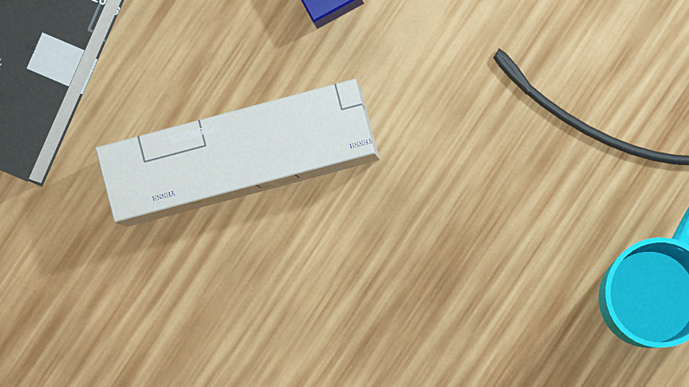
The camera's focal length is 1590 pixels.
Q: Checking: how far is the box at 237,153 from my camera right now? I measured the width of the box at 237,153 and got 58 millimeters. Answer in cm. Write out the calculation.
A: Real span = 5.8 cm, as given
Endpoints: (226, 113), (248, 194)
Span in pixels = sqrt((248 - 226)^2 + (194 - 113)^2) = 84 px
Distance from the camera = focal length * real span / span in pixels = 1590 * 5.8 / 84 = 109.8 cm
